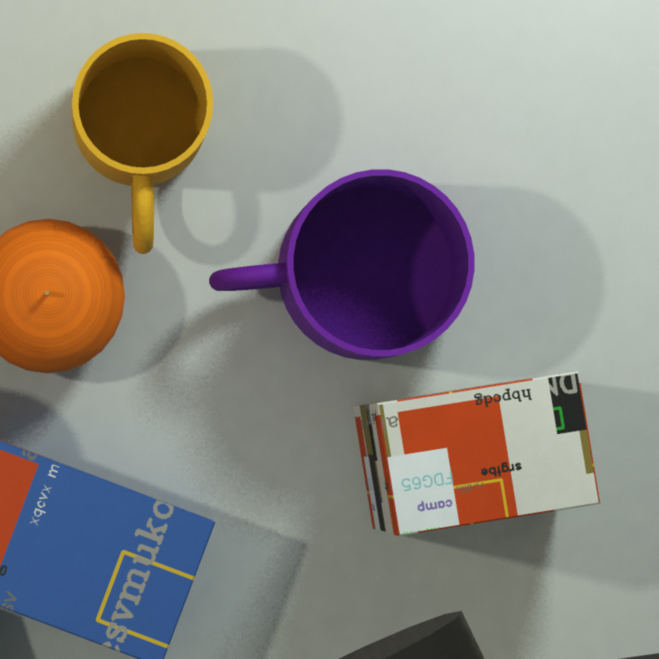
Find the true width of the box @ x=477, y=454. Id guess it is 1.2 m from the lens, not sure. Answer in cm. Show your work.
Distance from the camera ≈ 180.3 cm
Edge pixels: (466, 388), (487, 521)
Span in pixels = sqrt((487 - 466)^2 + (521 - 388)^2) = 135 px
Focal length ≈ 3880 px
Actual span = distance from the camera * span in pixels / focal length = 180.3 * 135 / 3880 = 6.3 cm
